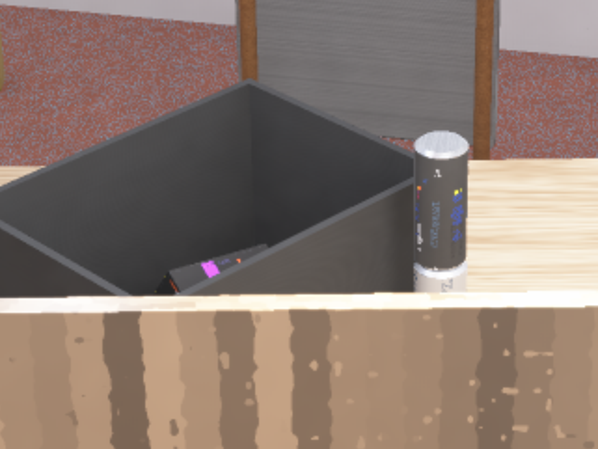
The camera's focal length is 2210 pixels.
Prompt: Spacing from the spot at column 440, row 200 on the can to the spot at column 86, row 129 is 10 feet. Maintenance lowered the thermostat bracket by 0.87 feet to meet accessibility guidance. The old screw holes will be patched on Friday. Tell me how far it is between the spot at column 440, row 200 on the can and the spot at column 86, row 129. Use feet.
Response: 10

